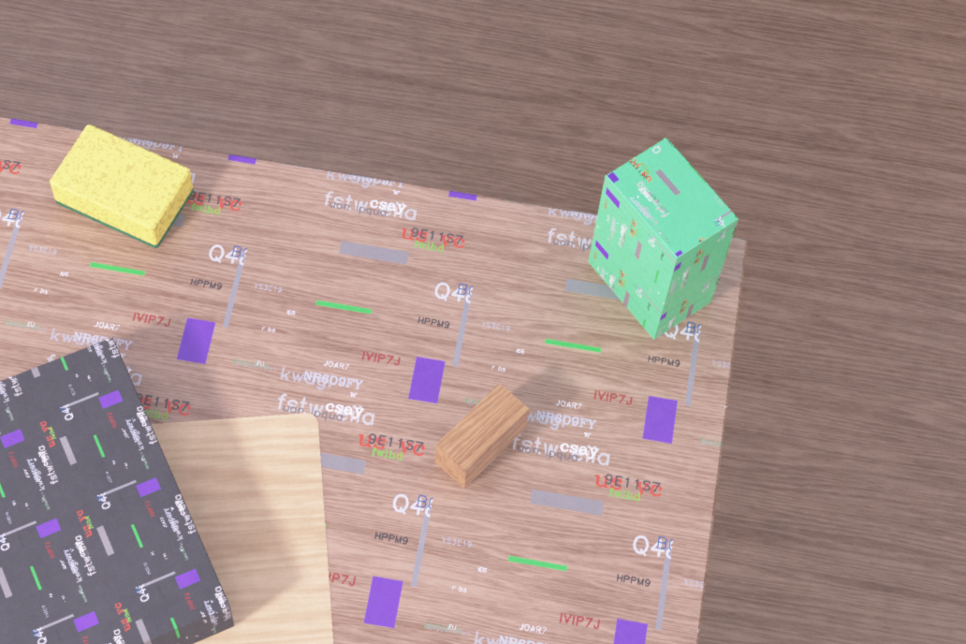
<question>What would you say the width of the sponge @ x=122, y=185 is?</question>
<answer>About 0.08 m.</answer>
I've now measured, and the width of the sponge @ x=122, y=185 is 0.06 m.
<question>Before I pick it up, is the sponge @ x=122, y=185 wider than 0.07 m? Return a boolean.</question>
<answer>False</answer>
